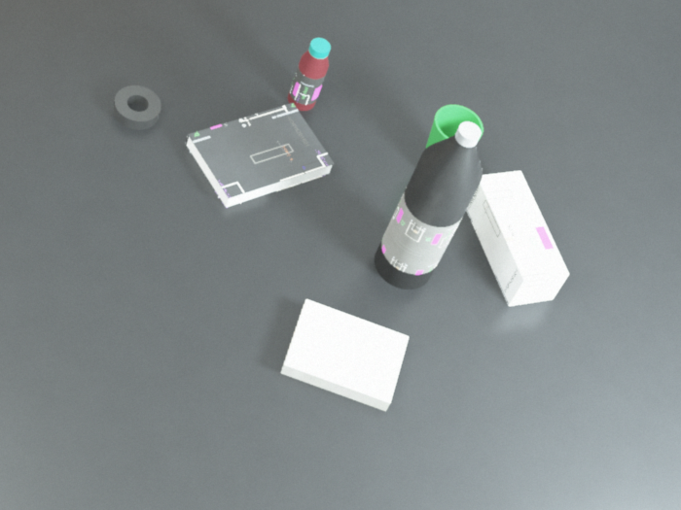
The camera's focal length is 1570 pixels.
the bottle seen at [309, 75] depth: 2.35 meters
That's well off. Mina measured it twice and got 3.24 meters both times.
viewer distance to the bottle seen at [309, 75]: 3.24 meters
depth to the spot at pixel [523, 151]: 3.42 meters
